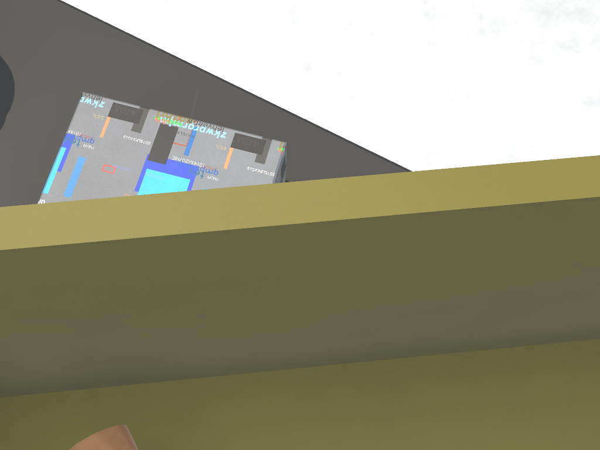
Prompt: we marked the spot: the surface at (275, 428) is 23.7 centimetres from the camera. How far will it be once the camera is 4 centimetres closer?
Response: 19.7 centimetres.

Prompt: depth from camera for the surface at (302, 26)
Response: 98.5 centimetres.

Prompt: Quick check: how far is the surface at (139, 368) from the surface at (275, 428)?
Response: 4.3 centimetres.

